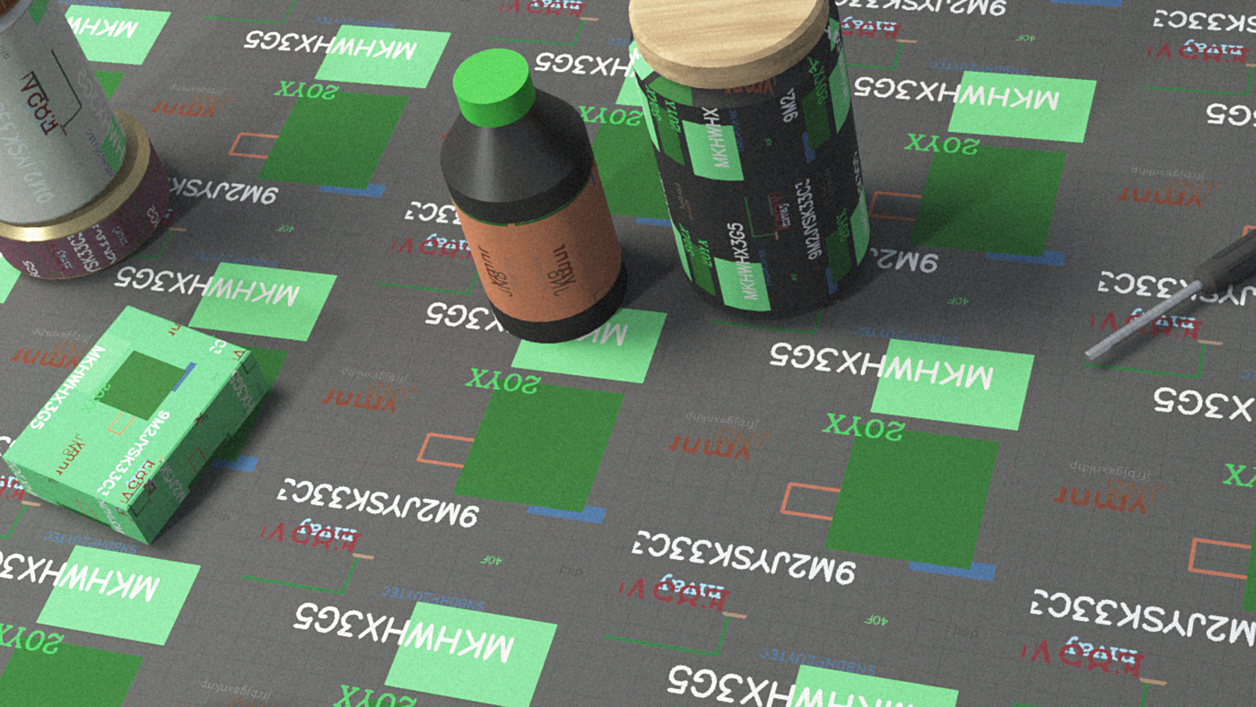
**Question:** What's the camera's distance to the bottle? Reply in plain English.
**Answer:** The z-distance from the camera to the bottle is 85.5 cm.

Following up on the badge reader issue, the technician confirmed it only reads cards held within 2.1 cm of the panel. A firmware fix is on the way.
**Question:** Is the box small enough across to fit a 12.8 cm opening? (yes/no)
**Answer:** Yes.

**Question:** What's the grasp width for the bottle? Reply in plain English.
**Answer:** In reality, the bottle is 5.9 cm wide.

